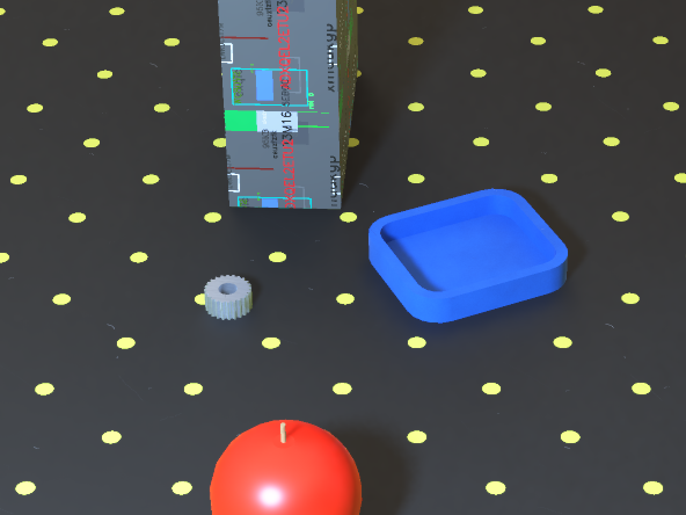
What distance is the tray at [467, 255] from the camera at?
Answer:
Around 1372 millimetres
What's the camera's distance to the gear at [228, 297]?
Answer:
Around 1330 millimetres
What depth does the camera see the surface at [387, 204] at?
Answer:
Around 1420 millimetres
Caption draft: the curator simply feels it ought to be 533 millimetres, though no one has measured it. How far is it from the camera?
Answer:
Around 1420 millimetres
